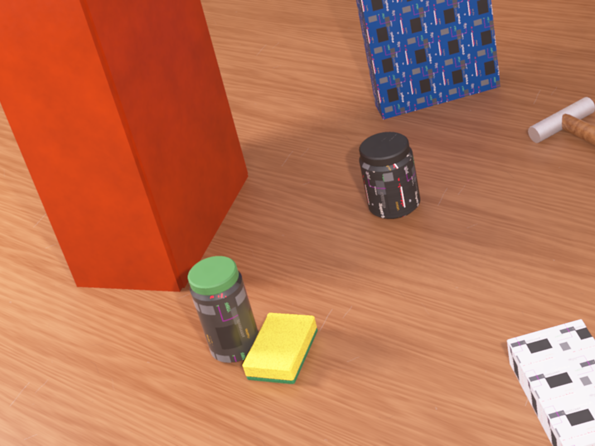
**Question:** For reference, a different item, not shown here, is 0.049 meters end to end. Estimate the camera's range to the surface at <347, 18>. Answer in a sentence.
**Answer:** The surface at <347, 18> has a depth from the camera of 2.12 meters.

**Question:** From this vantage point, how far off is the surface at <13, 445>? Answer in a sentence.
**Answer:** The surface at <13, 445> is at a depth of 1.33 meters.

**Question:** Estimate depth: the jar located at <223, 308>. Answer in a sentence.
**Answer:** Along the camera's viewing axis, the jar located at <223, 308> is 1.31 meters out.

